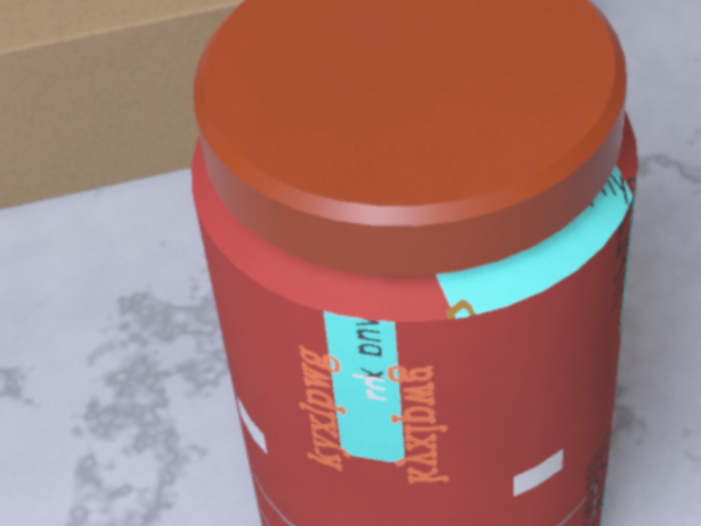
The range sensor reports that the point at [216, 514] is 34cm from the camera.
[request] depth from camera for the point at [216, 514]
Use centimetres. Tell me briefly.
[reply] That's 34cm.
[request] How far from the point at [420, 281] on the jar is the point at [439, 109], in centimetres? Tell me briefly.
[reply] It comes to 2.7cm.
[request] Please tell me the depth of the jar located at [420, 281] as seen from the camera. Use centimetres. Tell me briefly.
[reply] The camera is 22.7cm from the jar located at [420, 281].
